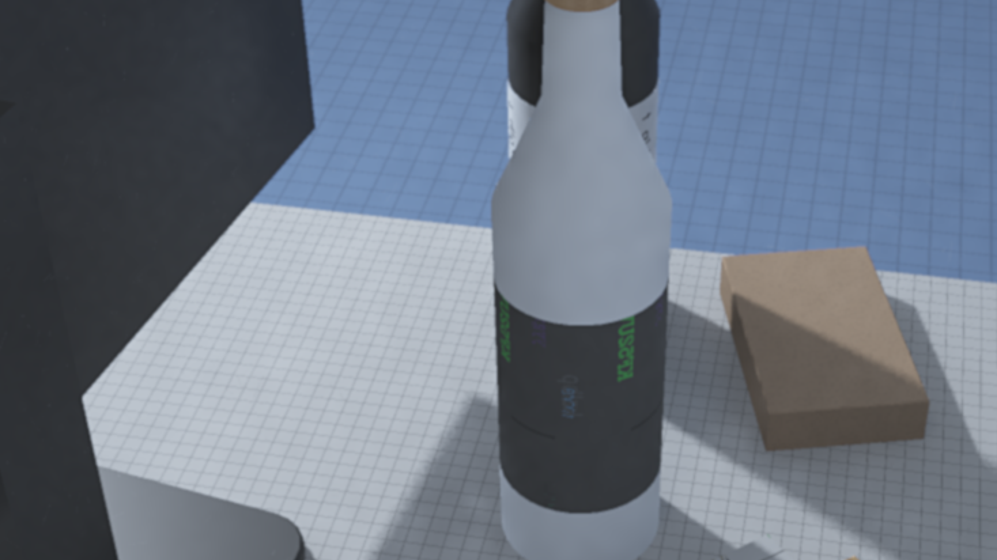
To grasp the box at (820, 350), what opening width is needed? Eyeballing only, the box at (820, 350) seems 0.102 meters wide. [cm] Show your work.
Depth ≈ 92.4 cm
Endpoints: (743, 370), (898, 325)
Apparent size = √((898 − 743)² + (370 − 325)²) = 161 px
Focal length ≈ 1780 px
Actual size = depth × apparent size ÷ focal length = 92.4 × 161 ÷ 1780 = 8.4 cm
